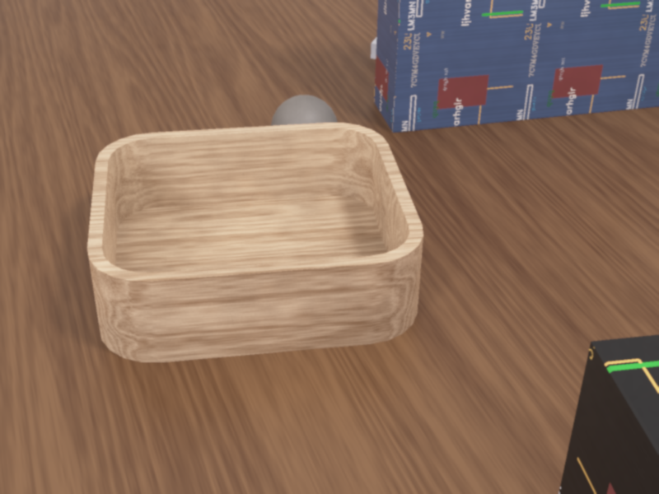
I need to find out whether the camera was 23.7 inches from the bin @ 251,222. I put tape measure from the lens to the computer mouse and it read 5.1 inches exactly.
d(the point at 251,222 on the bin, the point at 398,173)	4.5 inches.
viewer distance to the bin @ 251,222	26.4 inches.
